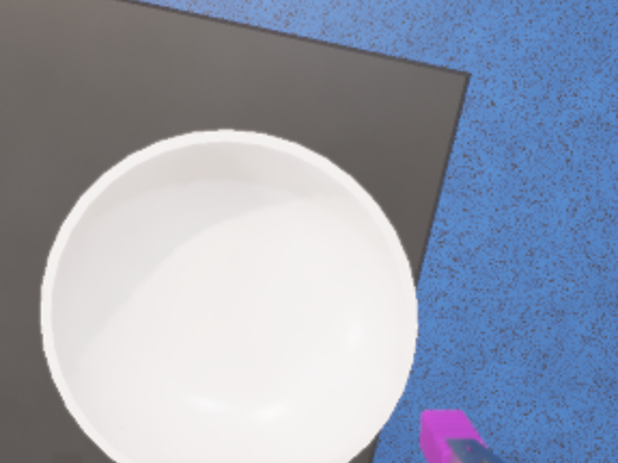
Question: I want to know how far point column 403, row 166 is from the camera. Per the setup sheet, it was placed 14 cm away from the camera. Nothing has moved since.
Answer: You said it's 14 cm.

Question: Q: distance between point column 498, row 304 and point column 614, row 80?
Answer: It comes to 26 cm.

